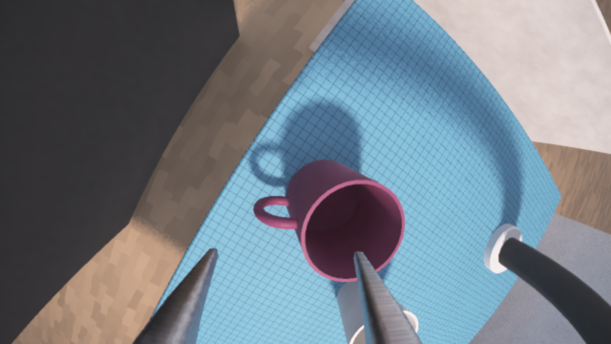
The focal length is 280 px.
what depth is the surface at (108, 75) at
roughly 14.7 inches

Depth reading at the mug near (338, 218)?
roughly 12.9 inches

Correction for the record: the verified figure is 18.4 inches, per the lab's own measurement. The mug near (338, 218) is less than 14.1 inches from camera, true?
no

